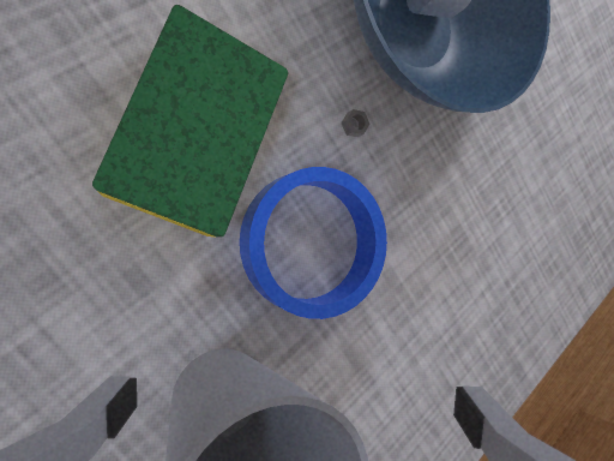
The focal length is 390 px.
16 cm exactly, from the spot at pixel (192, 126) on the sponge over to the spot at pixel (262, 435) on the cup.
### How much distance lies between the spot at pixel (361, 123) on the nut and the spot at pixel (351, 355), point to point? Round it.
15 cm

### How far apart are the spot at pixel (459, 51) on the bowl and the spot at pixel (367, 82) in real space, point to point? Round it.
8 cm

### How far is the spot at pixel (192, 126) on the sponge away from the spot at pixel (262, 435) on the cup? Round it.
16 cm

